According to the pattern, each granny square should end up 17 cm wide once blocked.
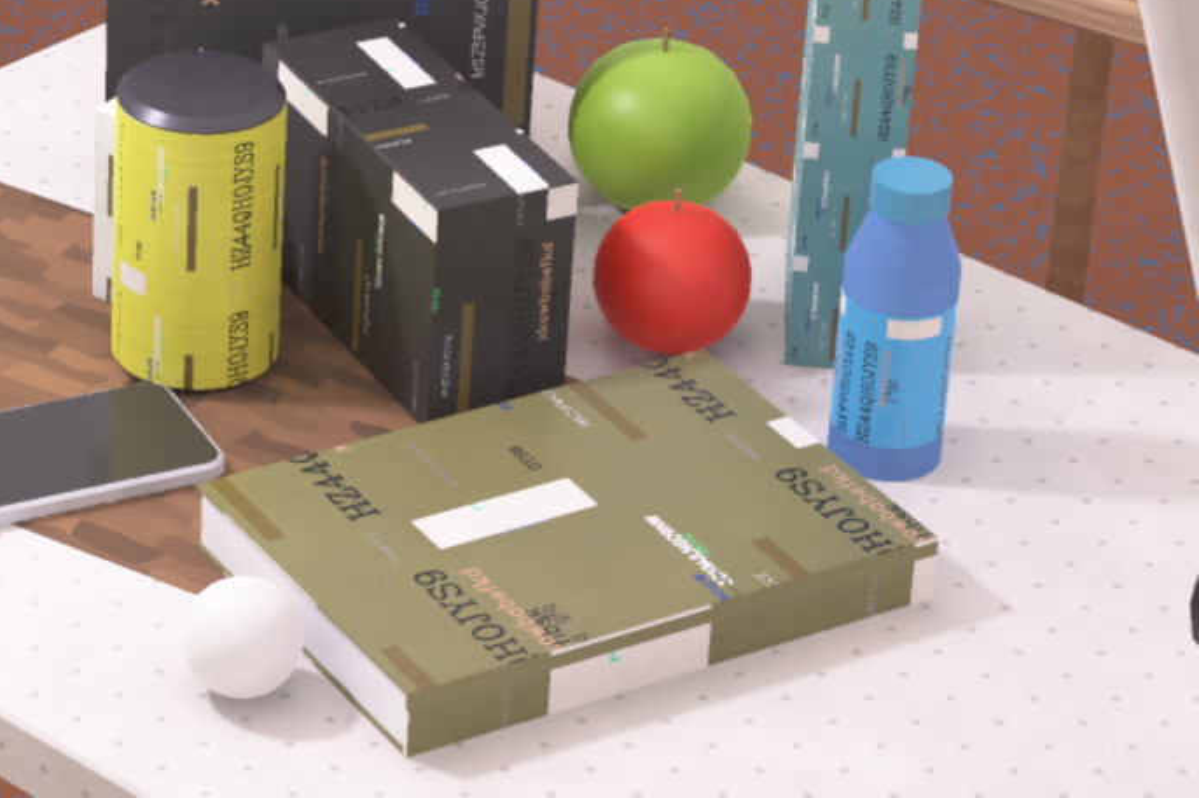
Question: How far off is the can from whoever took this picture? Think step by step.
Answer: Actual size ~ 6.5 cm
Endpoints: (115, 220), (283, 224)
Size in the image = sqrt((283 - 115)**2 + (224 - 220)**2) = 168 px
Focal length ~ 4760 px
Depth = focal length * actual size / size in the image = 4760 * 6.5 / 168 = 184.2 cm
